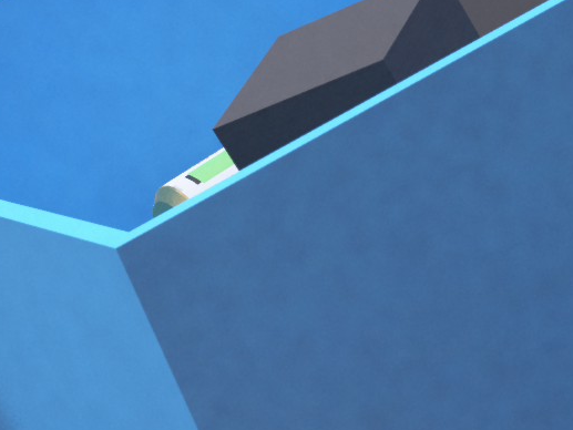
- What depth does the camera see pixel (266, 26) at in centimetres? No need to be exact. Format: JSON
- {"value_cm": 83}
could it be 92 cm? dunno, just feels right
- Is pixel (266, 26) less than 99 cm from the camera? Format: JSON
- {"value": true}
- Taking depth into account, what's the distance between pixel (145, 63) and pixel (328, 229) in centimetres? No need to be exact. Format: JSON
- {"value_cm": 41}
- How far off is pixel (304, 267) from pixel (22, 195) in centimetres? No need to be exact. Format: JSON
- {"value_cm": 40}
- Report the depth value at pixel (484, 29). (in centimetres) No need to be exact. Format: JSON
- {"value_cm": 58}
